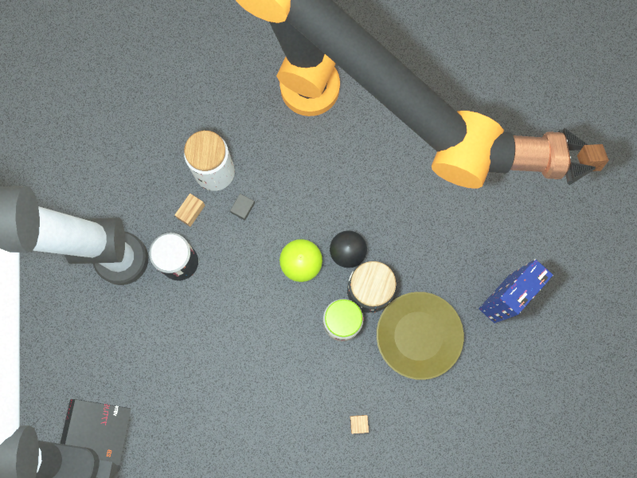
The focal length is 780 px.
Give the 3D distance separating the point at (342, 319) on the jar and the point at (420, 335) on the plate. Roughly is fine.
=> Around 18 cm.
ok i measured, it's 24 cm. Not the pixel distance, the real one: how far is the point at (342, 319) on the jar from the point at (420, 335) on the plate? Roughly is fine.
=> 24 cm.
